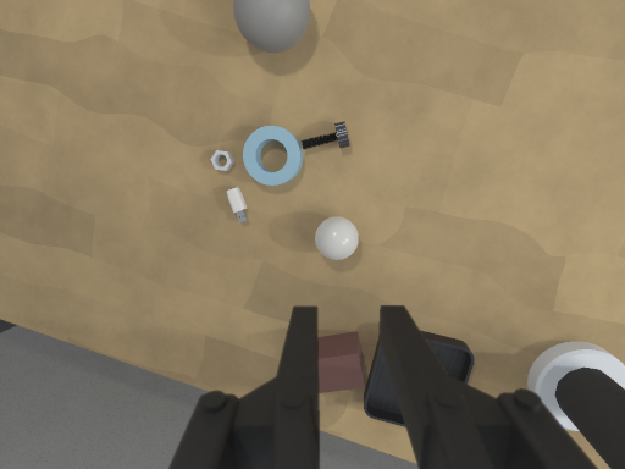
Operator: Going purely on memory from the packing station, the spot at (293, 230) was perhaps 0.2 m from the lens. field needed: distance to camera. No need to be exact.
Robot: 0.39 m
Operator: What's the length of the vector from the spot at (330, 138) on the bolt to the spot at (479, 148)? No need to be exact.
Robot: 0.14 m
